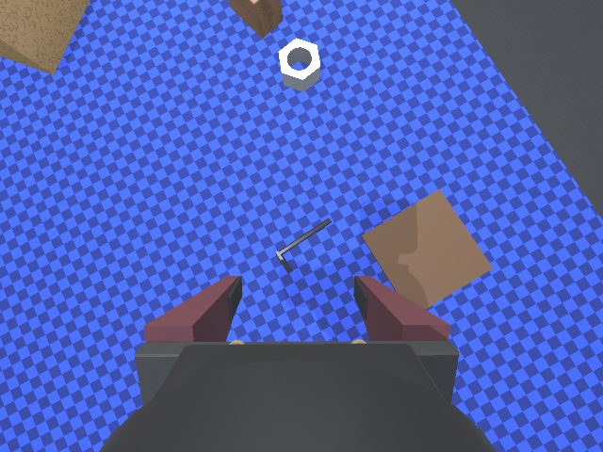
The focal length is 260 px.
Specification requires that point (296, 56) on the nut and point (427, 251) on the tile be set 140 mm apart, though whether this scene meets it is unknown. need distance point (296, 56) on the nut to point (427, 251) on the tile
The Euclidean distance from point (296, 56) on the nut to point (427, 251) on the tile measures 197 mm.
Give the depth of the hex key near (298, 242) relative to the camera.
The z-distance from the camera to the hex key near (298, 242) is 213 mm.
